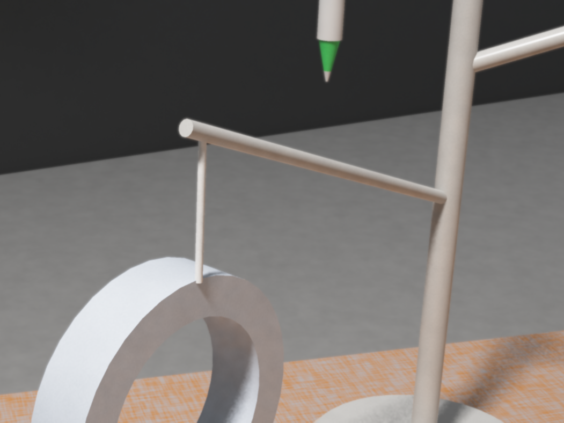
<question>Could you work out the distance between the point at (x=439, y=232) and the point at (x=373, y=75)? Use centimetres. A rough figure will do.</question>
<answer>Just about 393 centimetres.</answer>
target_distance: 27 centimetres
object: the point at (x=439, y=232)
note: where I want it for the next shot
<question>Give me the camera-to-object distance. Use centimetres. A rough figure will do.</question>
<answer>Depth: 50 centimetres.</answer>
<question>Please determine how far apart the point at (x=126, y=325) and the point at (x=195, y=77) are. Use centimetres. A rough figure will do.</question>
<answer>I get 355 centimetres.</answer>
